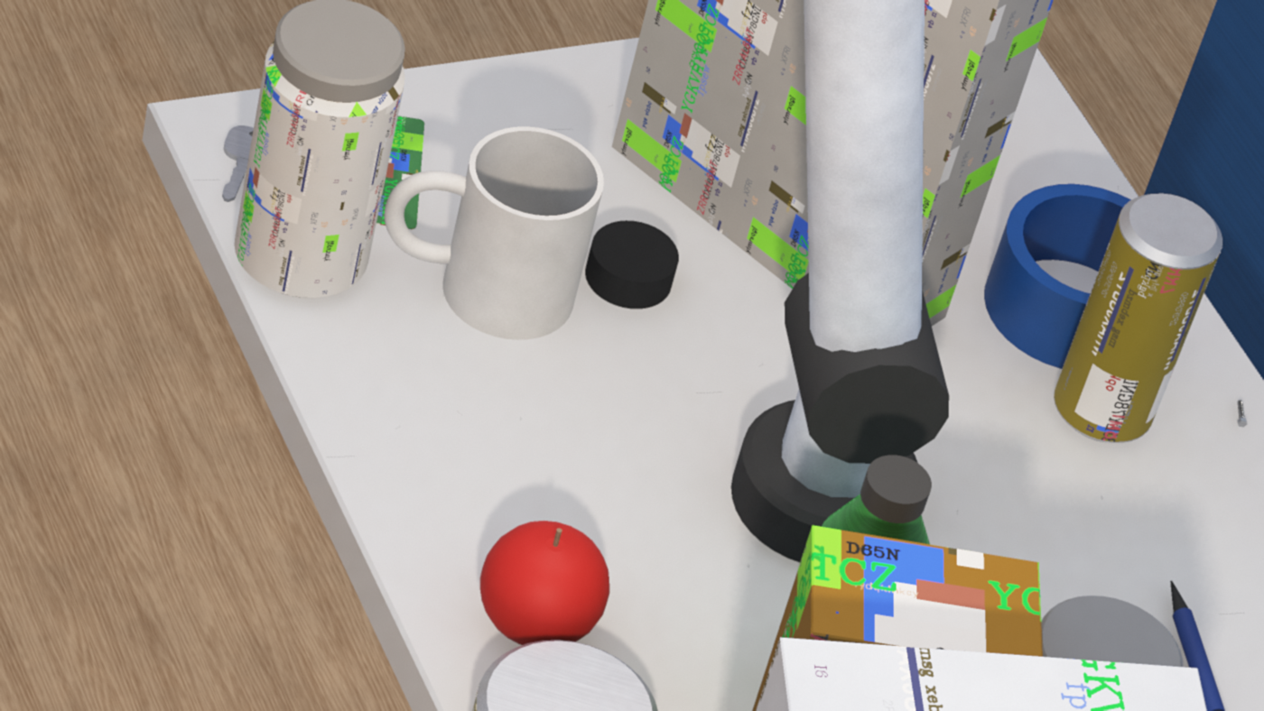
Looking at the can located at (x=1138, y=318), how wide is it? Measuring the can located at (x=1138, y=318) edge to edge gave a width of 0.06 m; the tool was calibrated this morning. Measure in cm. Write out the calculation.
True span = 6.0 cm, as given
There's nothing to calculate: the width is 6.0 cm.
